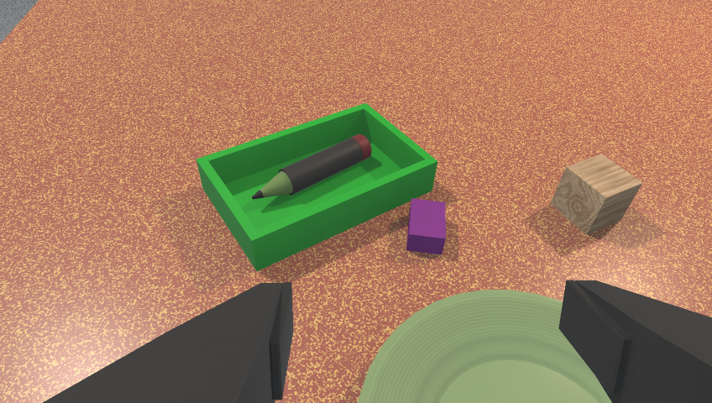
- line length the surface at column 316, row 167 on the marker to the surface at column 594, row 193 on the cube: 7 inches
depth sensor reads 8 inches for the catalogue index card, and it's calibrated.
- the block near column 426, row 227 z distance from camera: 11 inches
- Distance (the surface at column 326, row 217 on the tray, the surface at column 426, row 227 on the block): 2 inches
